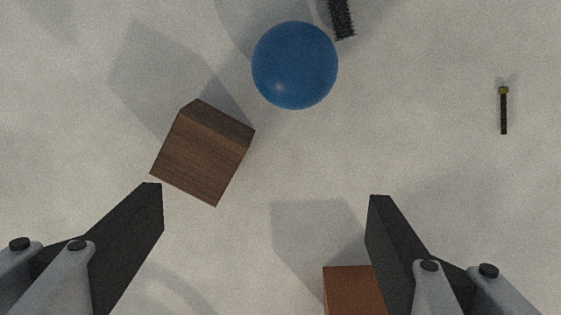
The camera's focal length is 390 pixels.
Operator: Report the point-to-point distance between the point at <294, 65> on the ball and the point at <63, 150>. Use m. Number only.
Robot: 0.141
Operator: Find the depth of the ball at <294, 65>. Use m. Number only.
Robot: 0.156
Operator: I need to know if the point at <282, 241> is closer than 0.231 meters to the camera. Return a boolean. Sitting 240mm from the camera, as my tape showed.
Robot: False
